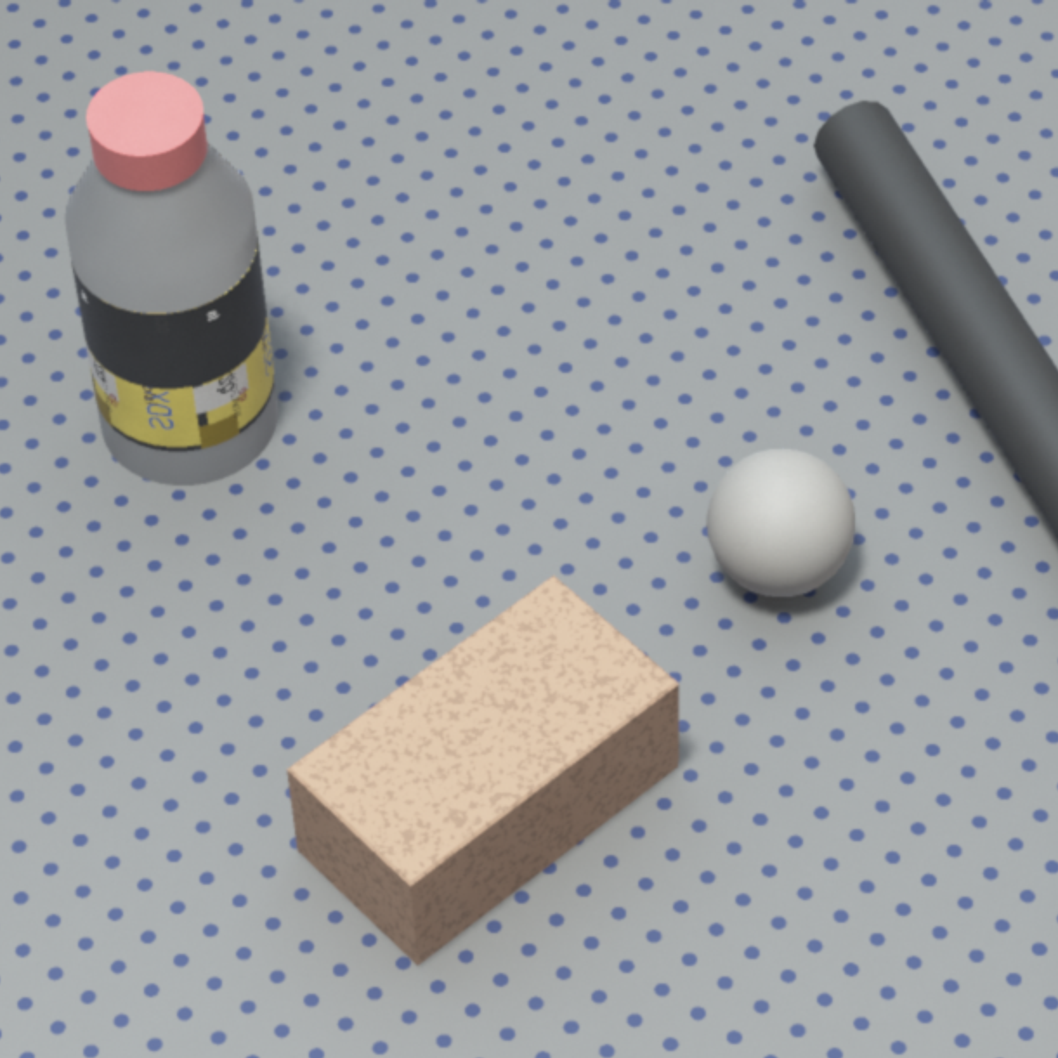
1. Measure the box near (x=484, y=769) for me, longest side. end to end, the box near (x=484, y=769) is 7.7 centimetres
7.7 centimetres
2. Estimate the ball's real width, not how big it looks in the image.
3 centimetres
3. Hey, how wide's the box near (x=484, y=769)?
4.6 centimetres
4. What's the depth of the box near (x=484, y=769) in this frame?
75.6 centimetres
